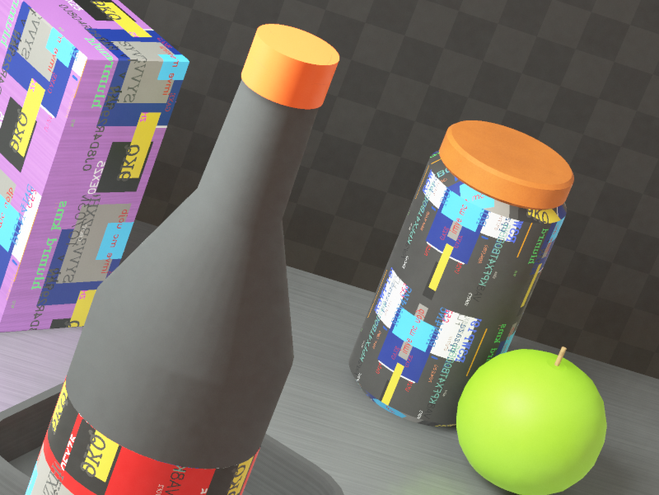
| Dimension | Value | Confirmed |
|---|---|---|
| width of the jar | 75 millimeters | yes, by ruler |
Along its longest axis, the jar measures 161 millimeters.
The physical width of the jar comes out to 75 millimeters.
